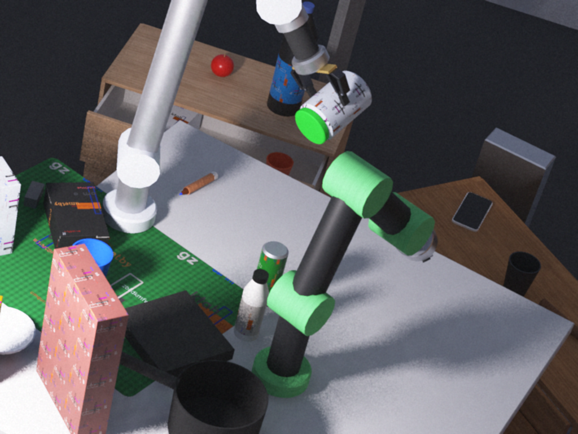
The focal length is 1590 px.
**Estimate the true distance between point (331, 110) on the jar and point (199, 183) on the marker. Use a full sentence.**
Taking depth into account, point (331, 110) on the jar and point (199, 183) on the marker are 1.4 feet apart.

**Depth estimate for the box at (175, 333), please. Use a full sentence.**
Along the camera's viewing axis, the box at (175, 333) is 9.9 feet out.

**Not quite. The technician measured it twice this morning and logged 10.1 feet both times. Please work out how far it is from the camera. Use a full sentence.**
The box at (175, 333) has a depth from the camera of 10.1 feet.

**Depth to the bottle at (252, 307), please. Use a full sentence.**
Measured from the camera, the bottle at (252, 307) is 10.1 feet away.

